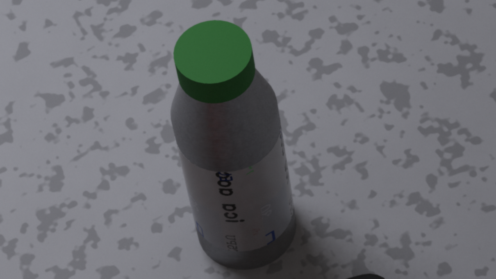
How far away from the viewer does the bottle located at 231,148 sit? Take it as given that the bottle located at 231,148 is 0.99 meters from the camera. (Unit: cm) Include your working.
Depth ≈ 99.0 cm, as given
So the depth is 99.0 cm.
